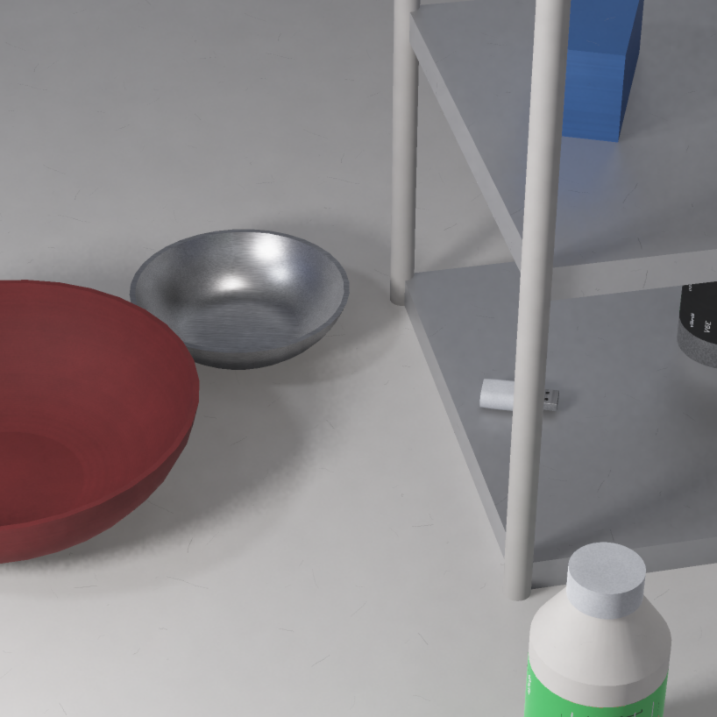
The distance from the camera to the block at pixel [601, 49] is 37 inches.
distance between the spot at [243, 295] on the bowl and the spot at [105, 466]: 6.4 inches.
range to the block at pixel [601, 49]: 37 inches.
